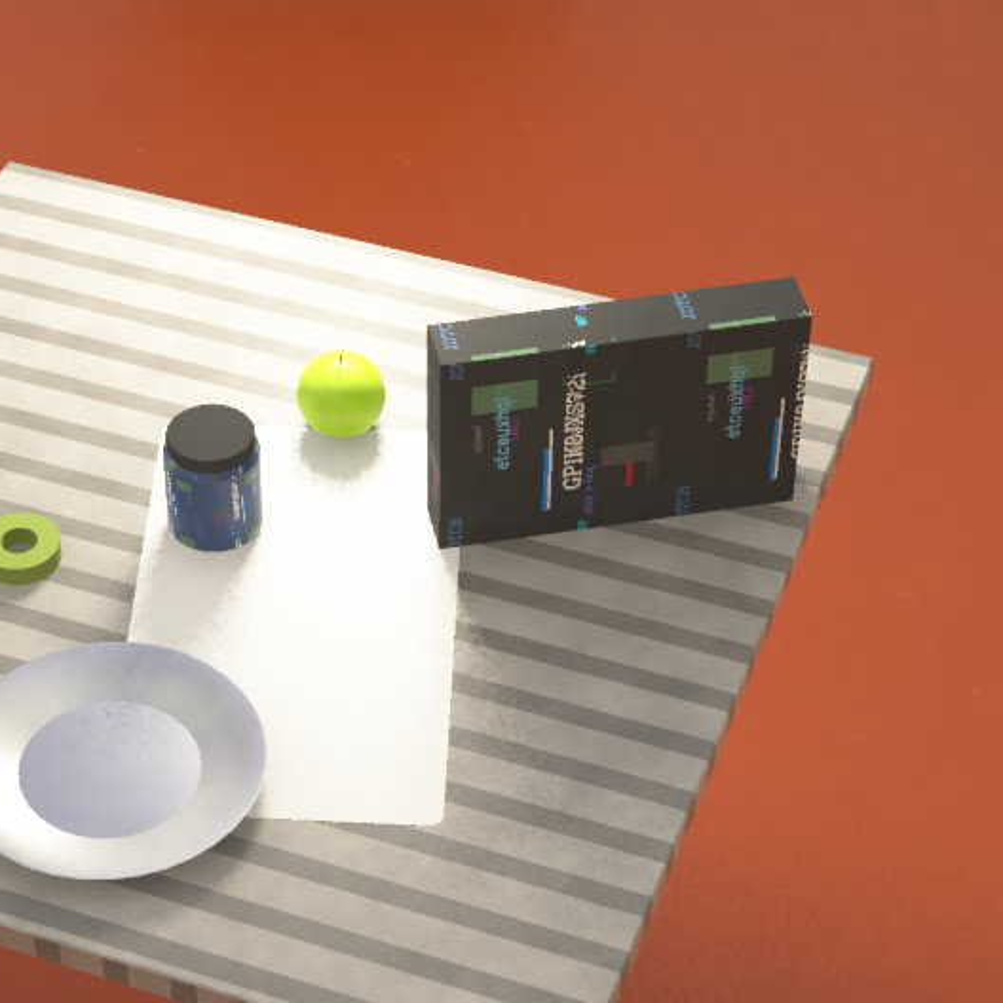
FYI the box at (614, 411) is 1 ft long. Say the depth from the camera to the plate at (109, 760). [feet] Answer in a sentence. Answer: Seen from the camera, the plate at (109, 760) lies at a depth of 7.9 ft.
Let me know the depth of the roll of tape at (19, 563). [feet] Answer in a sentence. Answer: The range from the camera to the roll of tape at (19, 563) is 8.4 ft.
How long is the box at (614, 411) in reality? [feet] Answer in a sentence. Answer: Along its longest axis, the box at (614, 411) measures 1 ft.
